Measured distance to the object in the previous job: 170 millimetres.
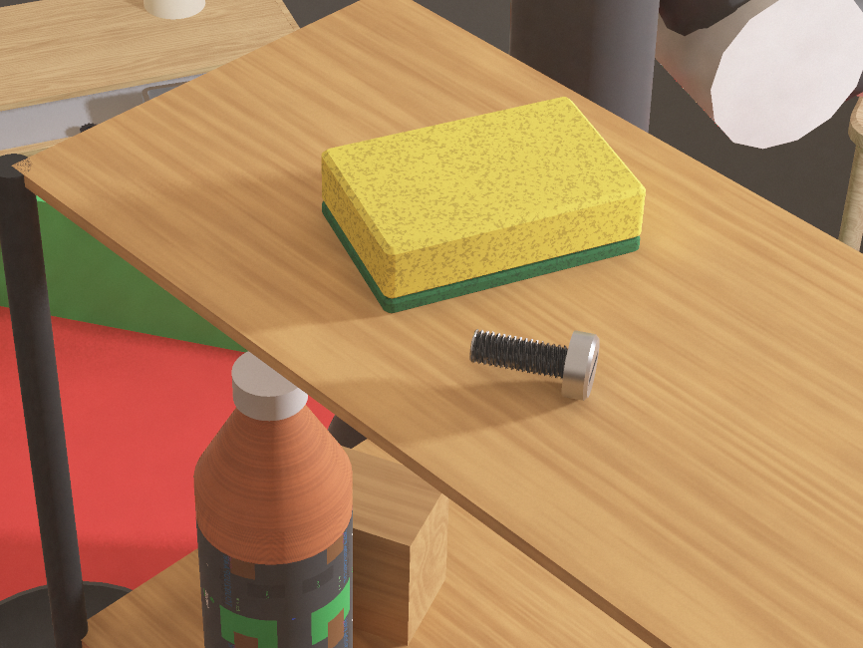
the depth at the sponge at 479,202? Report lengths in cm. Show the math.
True span ~ 10.9 cm
Edges: (337, 237), (624, 163)
Apparent span = sqrt((624 - 337)**2 + (237 - 163)**2) = 296 px
Focal length ~ 2040 px
Distance = focal length * true span / apparent span = 2040 * 10.9 / 296 = 75.1 cm
